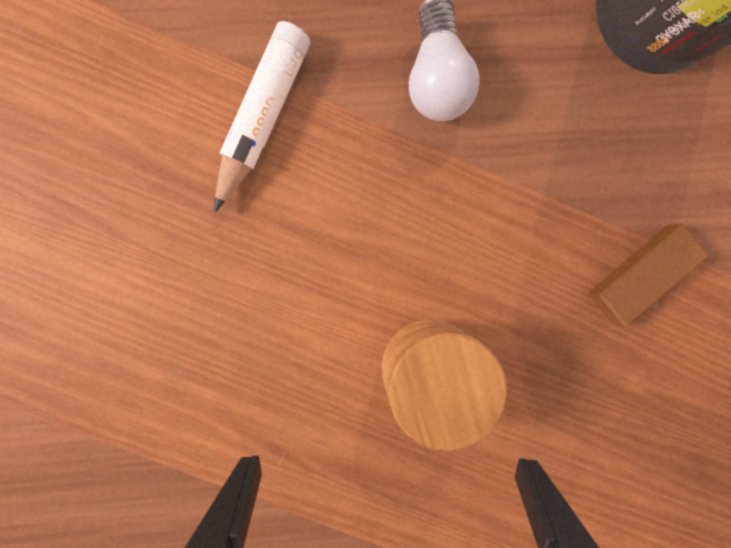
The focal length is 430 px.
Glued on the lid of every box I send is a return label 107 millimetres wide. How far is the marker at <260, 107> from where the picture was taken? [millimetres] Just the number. 205
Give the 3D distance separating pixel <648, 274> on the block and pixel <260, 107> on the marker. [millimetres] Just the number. 208
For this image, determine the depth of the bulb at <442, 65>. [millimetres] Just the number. 193
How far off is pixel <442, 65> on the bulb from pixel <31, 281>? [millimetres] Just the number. 227
